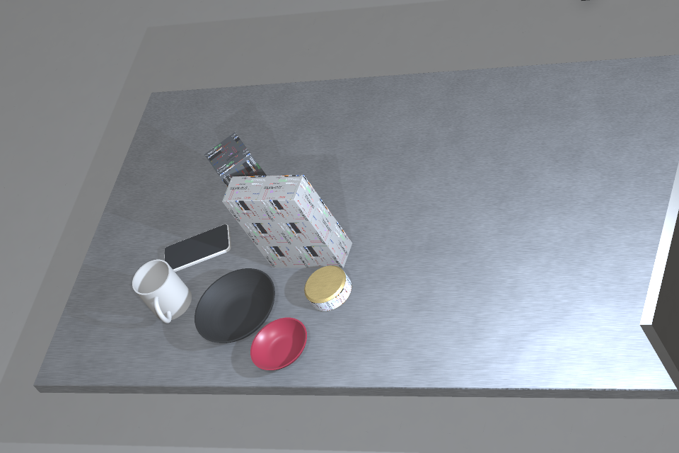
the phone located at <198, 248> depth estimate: 14.2 ft.
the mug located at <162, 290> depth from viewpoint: 13.7 ft.
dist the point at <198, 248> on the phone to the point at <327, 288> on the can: 1.2 ft.
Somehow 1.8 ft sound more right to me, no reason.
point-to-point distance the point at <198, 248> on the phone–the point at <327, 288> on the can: 1.2 ft.
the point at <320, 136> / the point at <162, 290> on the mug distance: 1.5 ft.
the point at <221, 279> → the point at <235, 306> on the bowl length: 0.2 ft.
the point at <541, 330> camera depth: 12.6 ft.
